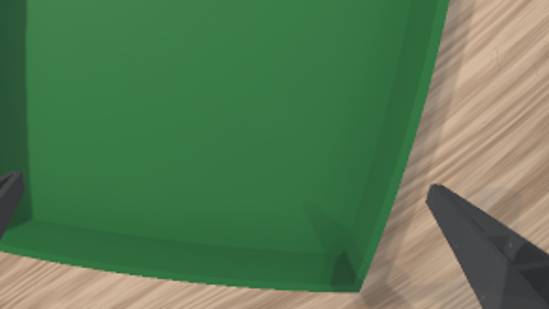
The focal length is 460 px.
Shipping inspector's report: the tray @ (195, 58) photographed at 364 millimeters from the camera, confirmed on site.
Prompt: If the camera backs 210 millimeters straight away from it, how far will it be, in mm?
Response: 574 millimeters

